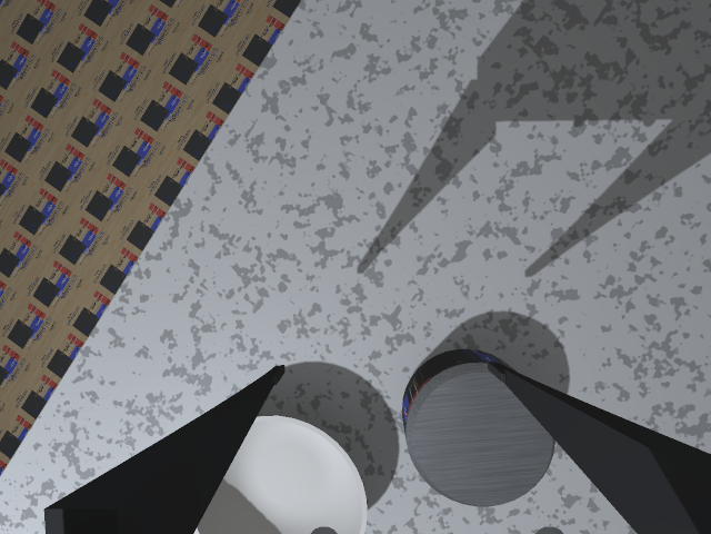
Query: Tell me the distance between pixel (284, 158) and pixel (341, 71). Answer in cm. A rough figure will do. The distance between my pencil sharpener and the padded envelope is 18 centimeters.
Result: 7
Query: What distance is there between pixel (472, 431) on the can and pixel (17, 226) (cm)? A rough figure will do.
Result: 149
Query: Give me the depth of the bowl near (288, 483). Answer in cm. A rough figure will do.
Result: 21
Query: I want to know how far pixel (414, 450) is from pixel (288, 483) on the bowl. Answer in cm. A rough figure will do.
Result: 10
